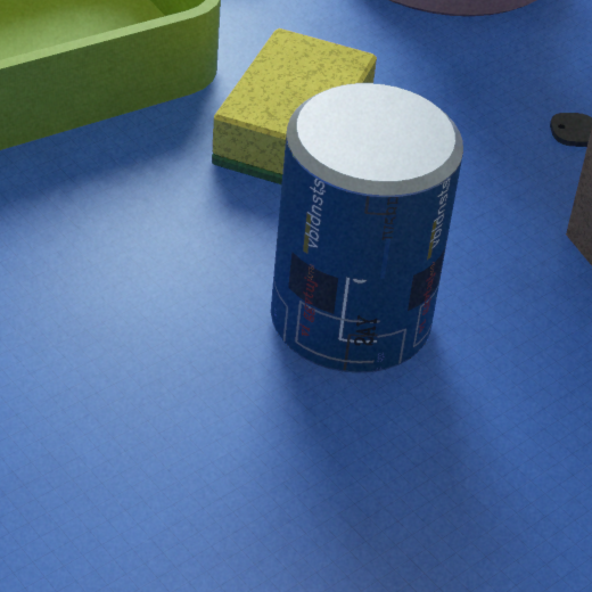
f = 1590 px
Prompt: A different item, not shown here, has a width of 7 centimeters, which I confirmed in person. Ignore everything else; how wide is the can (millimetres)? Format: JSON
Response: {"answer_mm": 71}

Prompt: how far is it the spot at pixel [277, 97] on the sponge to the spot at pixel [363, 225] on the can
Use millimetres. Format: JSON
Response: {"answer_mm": 175}

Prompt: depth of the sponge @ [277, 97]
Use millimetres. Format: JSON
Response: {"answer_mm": 801}

